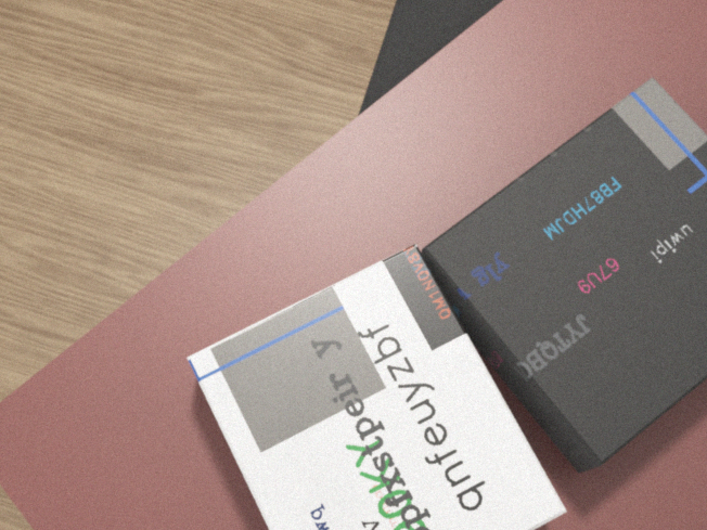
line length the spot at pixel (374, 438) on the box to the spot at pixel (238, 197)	94.3 cm
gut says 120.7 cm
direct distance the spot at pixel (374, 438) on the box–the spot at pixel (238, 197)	94.3 cm
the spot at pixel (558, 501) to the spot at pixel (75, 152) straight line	102.6 cm
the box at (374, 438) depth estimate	28.7 cm
